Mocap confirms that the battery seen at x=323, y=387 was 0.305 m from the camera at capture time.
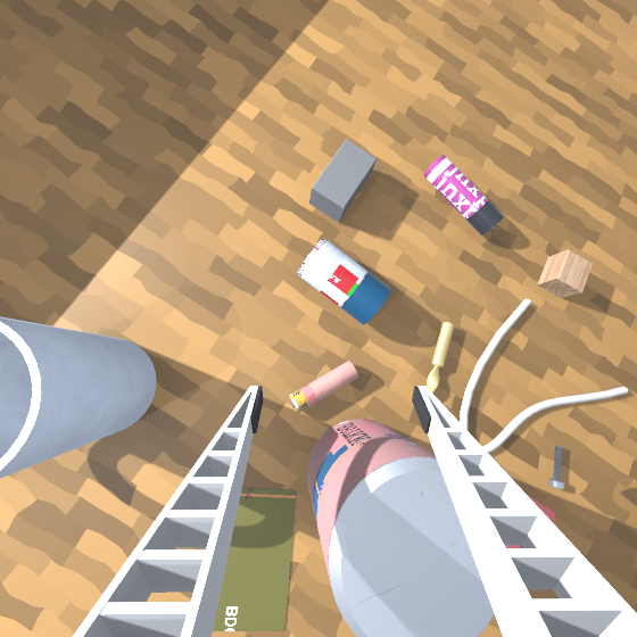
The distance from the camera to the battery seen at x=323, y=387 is 0.305 m.
